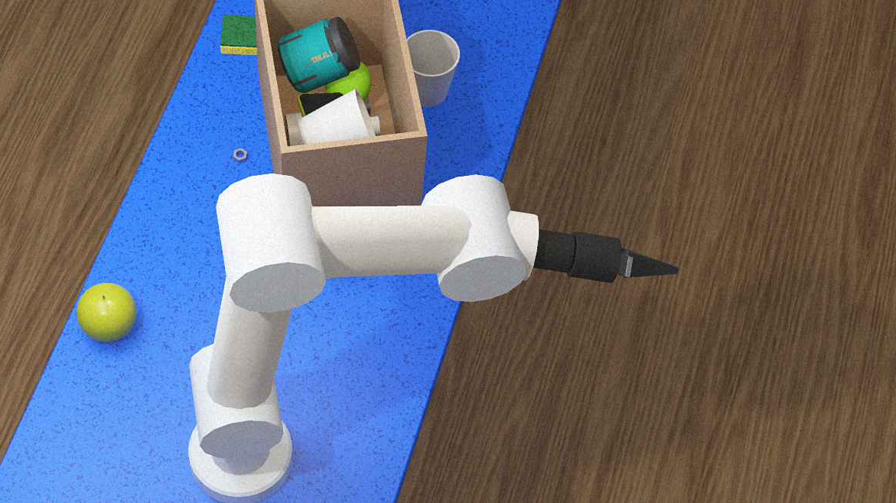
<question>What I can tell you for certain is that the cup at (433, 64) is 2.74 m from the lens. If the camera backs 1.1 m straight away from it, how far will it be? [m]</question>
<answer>3.84 m.</answer>
